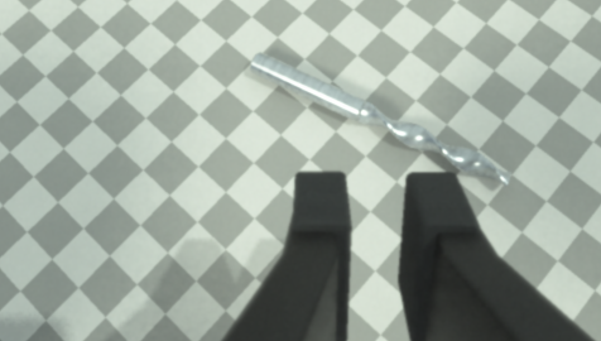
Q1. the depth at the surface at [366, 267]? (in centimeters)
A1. 13.9

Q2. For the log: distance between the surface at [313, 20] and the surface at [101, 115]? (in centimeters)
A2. 6

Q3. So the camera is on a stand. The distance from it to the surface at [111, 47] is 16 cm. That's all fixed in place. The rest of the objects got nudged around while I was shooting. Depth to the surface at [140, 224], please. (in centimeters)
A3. 14.6

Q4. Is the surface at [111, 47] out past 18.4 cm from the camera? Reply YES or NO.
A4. NO

